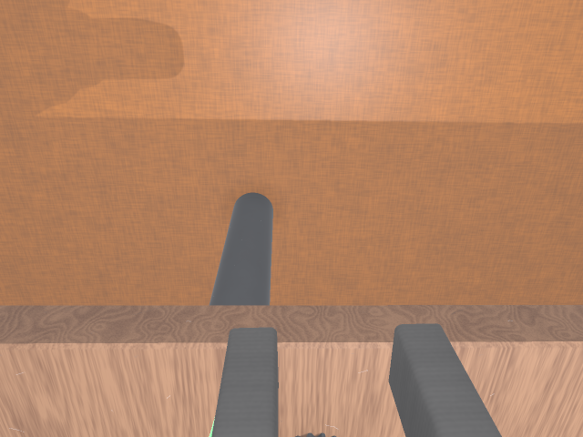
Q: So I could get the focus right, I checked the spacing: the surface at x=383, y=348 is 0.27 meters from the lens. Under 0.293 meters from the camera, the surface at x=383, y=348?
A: yes
